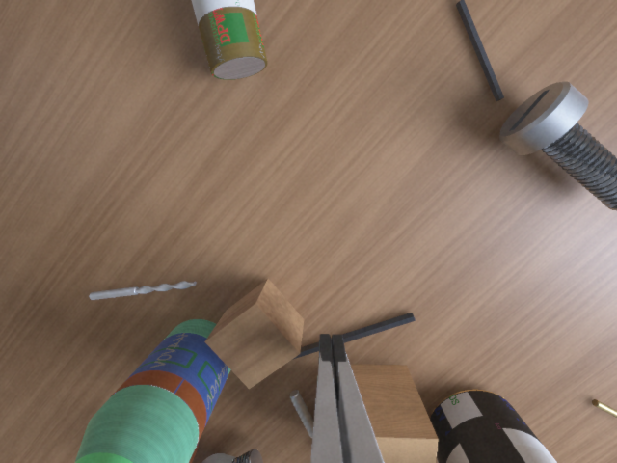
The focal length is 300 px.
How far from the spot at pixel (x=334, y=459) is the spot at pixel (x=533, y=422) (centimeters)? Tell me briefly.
roughly 18.1 centimetres
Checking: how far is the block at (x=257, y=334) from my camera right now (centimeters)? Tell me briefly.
14 centimetres from the camera.
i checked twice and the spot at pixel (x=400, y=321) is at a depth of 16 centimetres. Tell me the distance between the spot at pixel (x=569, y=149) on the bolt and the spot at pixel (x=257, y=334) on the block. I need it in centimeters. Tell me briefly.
Straight line: 15.6 centimetres.
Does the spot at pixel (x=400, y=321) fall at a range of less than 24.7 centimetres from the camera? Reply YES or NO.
YES
